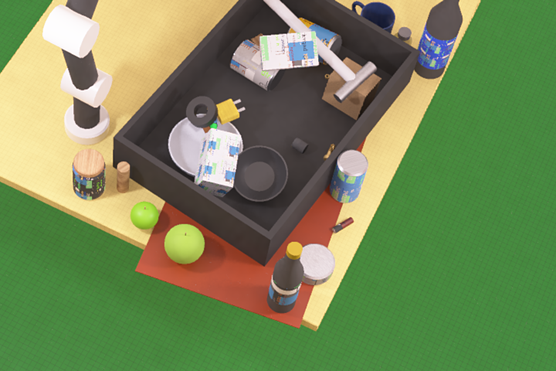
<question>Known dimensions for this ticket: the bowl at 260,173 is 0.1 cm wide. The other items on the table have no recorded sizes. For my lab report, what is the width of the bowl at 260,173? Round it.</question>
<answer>That 0.1 cm doesn't fit this picture. I'd estimate 0.1 m.</answer>
